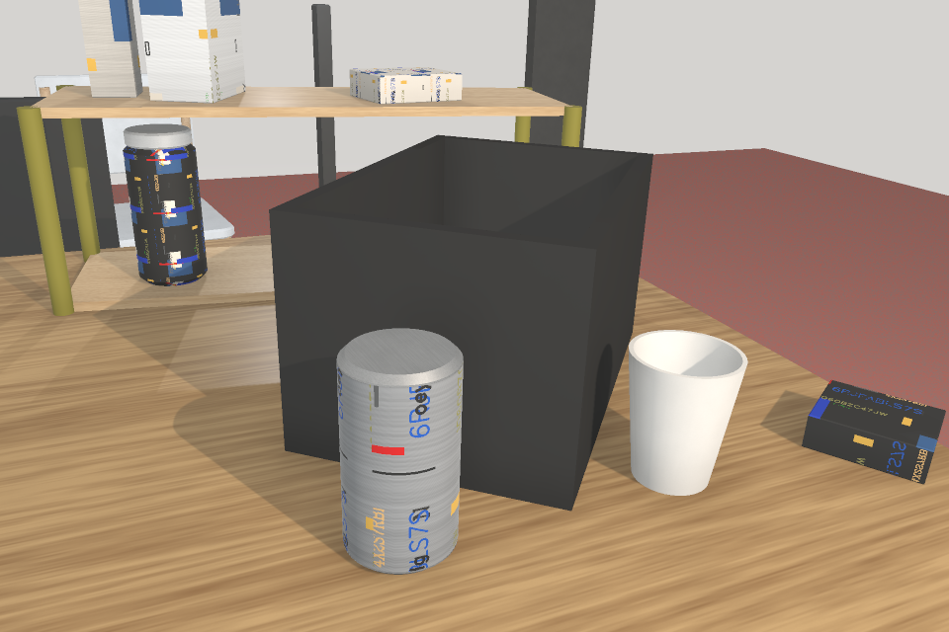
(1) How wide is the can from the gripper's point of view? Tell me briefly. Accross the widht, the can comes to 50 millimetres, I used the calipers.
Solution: 50 millimetres, as you mentioned.
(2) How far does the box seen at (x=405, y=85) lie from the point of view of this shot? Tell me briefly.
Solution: The camera is 628 millimetres from the box seen at (x=405, y=85).
